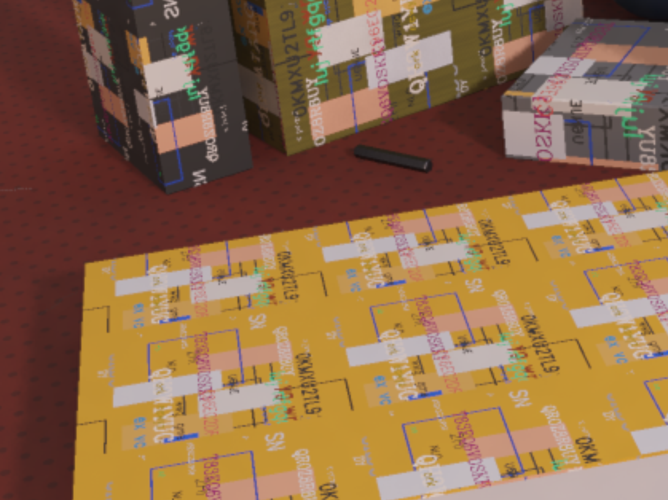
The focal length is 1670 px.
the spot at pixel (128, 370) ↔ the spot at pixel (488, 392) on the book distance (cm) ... 11.1
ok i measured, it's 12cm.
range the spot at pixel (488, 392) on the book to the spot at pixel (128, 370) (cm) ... 12
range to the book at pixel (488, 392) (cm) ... 51
